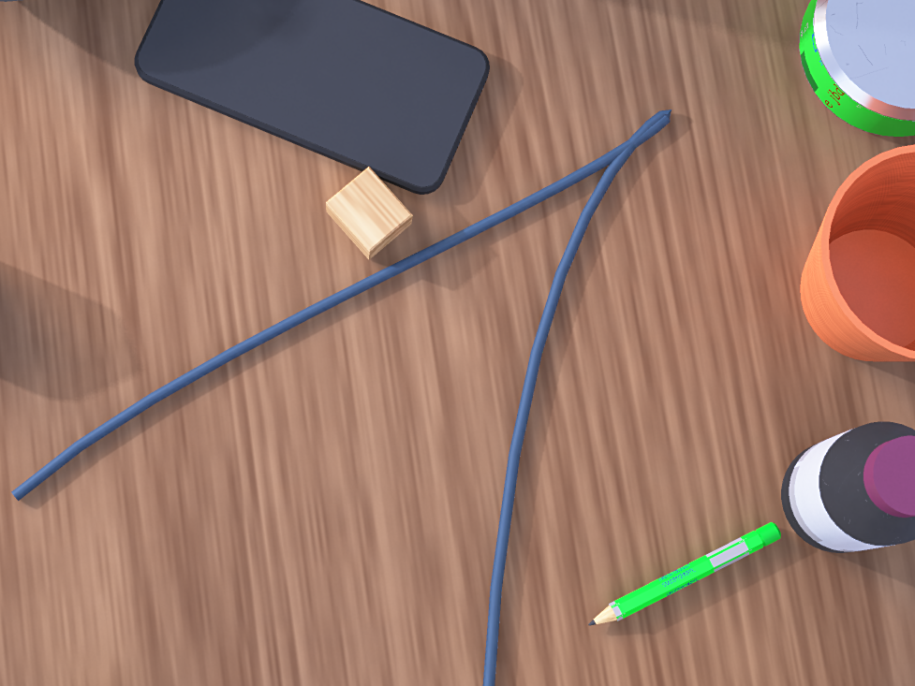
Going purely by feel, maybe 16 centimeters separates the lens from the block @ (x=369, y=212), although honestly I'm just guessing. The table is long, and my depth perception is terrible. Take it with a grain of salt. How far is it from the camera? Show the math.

Physical size: about 2.7 cm
Edges: (345, 233), (392, 192)
Size in pixels = sqrt((392 - 345)^2 + (233 - 192)^2) = 62 px
Focal length: about 1780 px
Distance = focal length * physical size / size in pixels = 1780 * 2.7 / 62 = 77.5 cm
